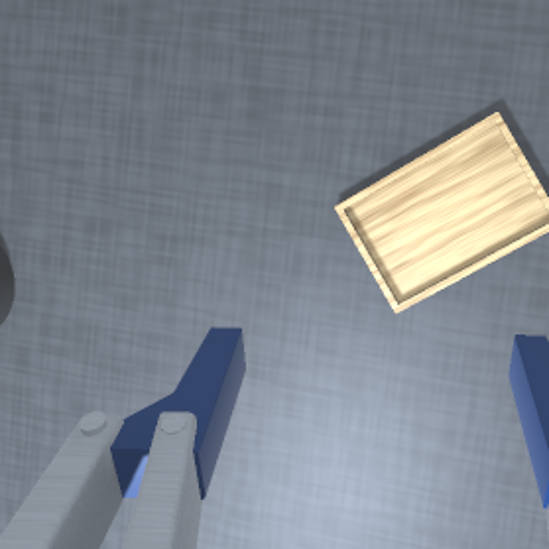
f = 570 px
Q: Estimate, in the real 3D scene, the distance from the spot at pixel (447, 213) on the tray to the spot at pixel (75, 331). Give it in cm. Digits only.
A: 28.8
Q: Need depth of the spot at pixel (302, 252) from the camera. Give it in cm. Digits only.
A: 40.1
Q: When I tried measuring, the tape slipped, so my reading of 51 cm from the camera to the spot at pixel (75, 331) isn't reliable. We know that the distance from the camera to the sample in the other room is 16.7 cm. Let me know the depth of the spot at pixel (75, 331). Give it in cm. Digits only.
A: 46.9
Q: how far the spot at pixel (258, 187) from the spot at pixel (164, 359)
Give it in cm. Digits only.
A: 14.5
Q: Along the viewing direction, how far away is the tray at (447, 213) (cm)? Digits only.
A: 36
